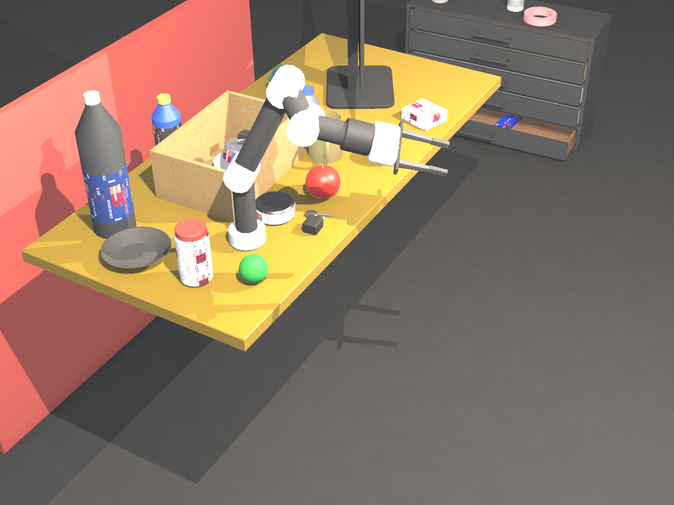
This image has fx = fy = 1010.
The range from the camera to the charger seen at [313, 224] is 207 cm.
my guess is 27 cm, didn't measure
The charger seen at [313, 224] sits 207 cm from the camera.
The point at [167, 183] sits 215 cm from the camera.
